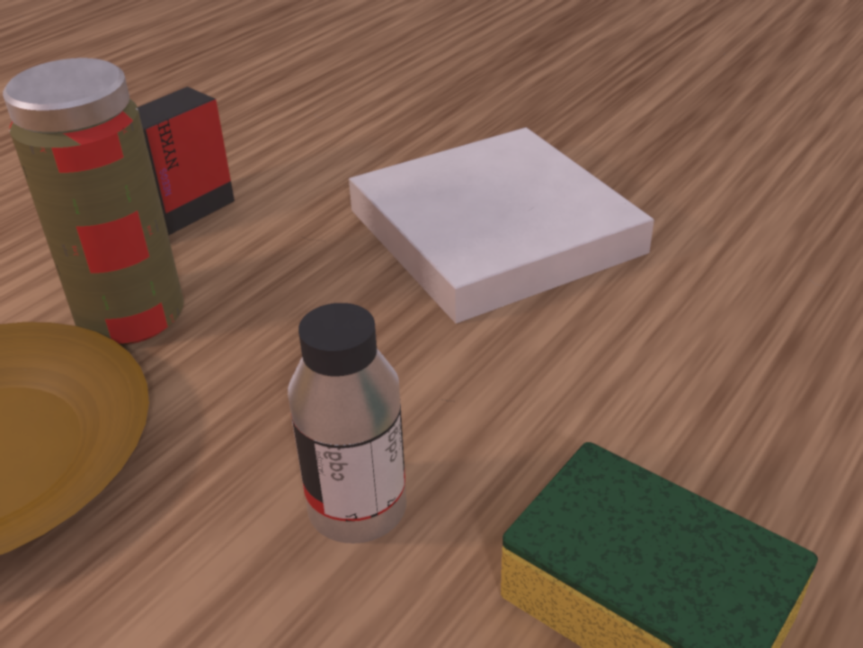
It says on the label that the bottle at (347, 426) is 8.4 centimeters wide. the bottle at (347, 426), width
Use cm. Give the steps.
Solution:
Real size = 8.4 cm (from the question)
There's nothing to calculate: the width is 8.4 cm.
